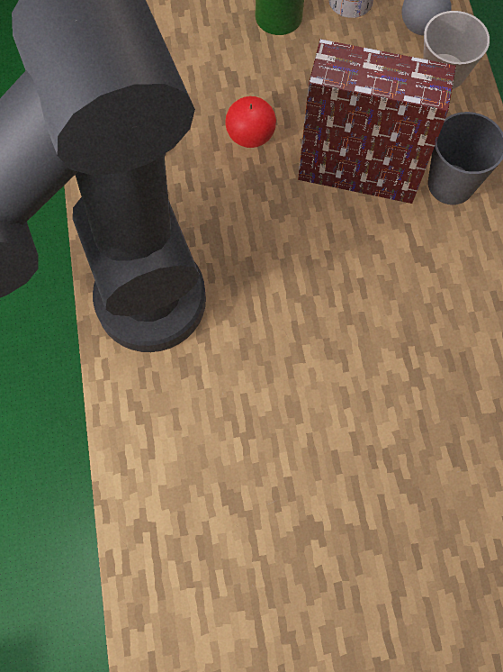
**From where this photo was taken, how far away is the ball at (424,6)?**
1149 millimeters

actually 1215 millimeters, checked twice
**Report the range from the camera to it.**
1215 millimeters

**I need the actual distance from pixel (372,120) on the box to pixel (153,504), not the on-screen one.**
545 millimeters

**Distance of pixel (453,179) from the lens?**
1104 millimeters

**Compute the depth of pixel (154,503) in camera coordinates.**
1049 millimeters

